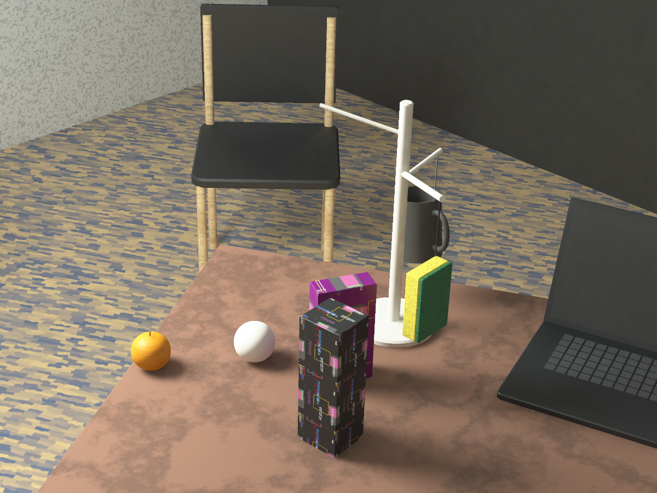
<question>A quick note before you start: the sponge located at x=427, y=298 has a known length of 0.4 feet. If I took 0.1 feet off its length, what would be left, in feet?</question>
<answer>Going by the figure you gave, it's 0.3 feet.</answer>
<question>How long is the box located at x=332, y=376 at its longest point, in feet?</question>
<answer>It's 0.8 feet long.</answer>
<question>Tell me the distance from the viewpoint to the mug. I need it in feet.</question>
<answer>6.6 feet from the camera.</answer>
